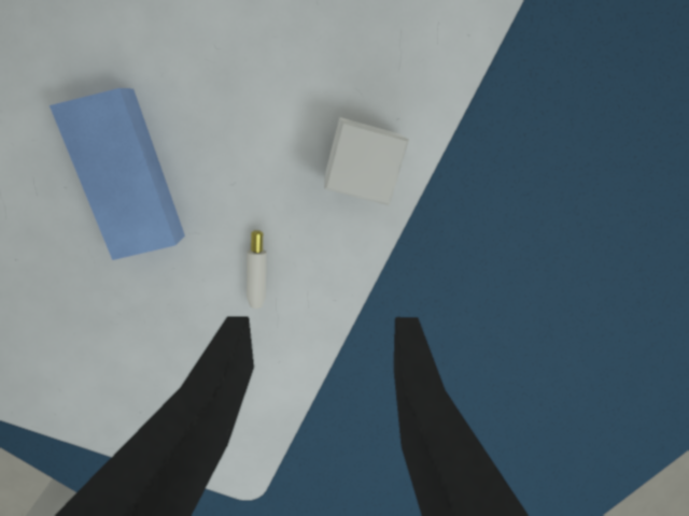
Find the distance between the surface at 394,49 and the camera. 290mm.
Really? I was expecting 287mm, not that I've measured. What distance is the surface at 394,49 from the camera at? 290mm.
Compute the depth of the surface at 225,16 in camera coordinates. 281mm.
